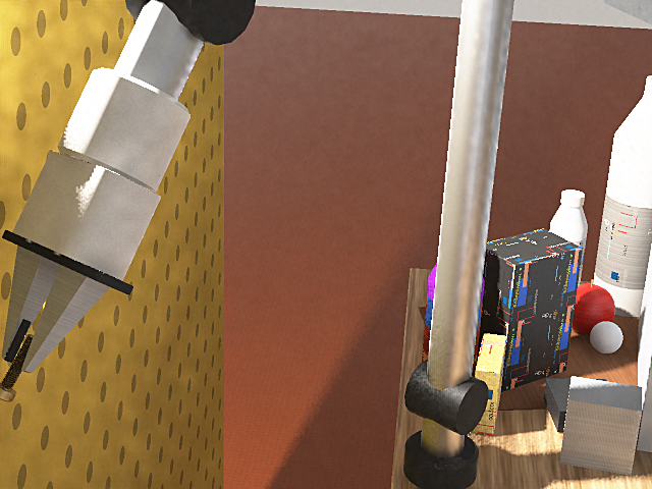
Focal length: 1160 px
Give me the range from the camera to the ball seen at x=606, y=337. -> 141.8 cm
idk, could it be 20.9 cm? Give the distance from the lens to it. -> 141.8 cm
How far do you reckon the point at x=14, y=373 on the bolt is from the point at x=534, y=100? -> 403.5 cm
